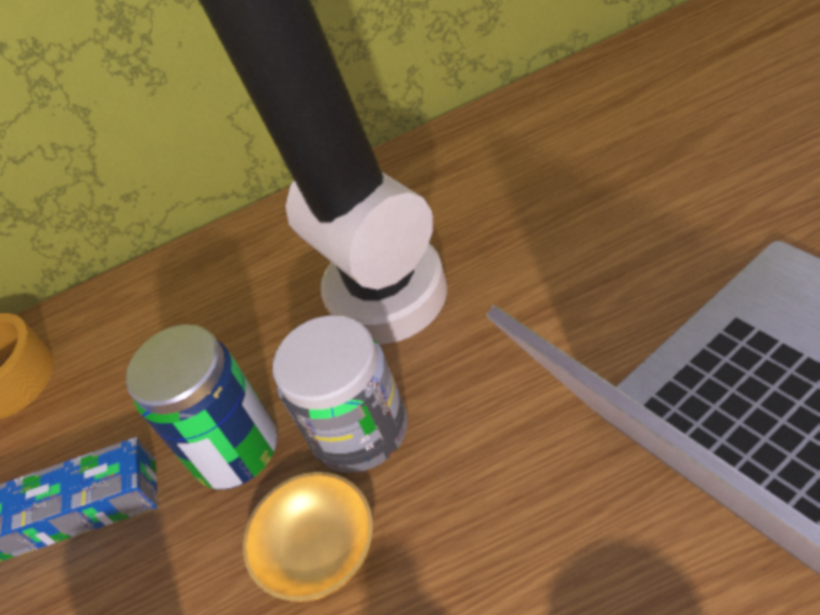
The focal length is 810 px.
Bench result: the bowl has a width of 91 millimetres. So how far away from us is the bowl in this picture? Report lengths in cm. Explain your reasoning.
Real size ~ 9.1 cm (as stated)
Edges: (259, 586), (357, 488)
Size in the image = sqrt((357 - 259)**2 + (586 - 488)**2) = 139 px
Depth = focal length * real size / size in the image = 810 * 9.1 / 139 = 53.0 cm
